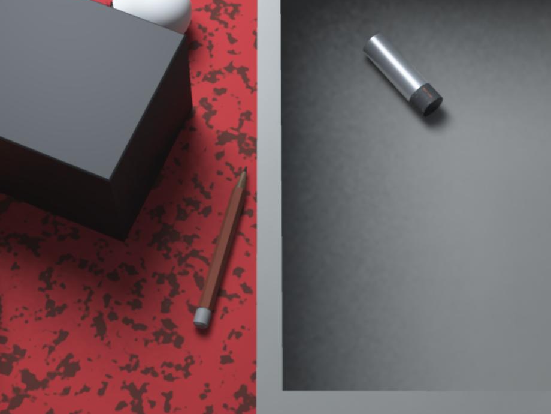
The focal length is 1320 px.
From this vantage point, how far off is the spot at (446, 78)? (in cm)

70.9 cm.

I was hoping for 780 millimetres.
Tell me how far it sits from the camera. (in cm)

70.9 cm.

